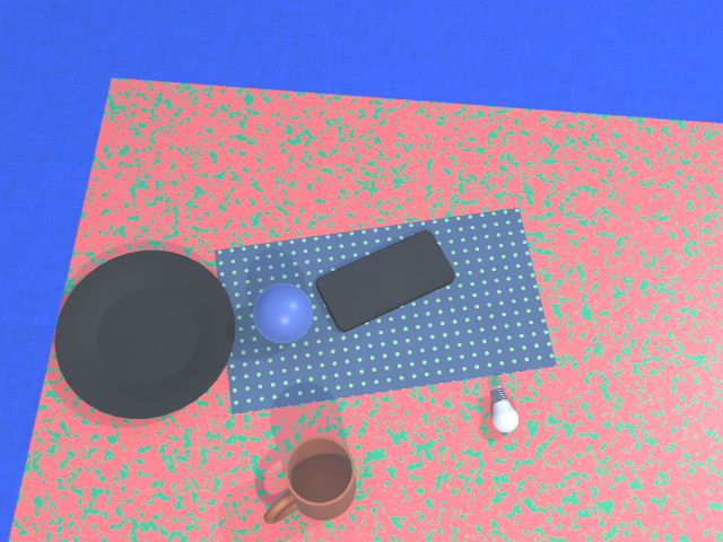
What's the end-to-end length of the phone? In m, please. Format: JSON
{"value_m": 0.151}
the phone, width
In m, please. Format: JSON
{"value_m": 0.073}
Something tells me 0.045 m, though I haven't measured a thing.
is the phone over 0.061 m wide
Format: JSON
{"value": true}
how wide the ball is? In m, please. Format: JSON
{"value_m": 0.064}
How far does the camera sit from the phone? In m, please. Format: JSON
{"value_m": 1.219}
